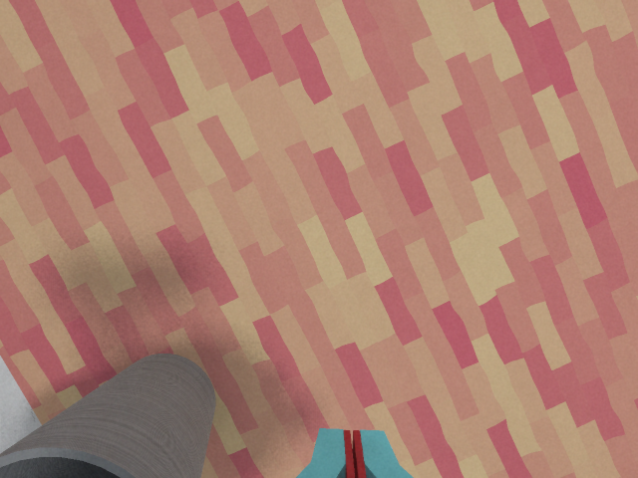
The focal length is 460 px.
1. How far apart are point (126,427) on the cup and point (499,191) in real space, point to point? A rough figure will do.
Roughly 0.2 m.
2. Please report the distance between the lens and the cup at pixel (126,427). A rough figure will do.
Roughly 0.16 m.
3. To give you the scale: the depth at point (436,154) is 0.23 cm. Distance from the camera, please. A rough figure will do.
I think there's been a mix-up: it looks like 0.23 m, not 0.23 cm.
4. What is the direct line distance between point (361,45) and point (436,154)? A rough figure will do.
Roughly 0.07 m.
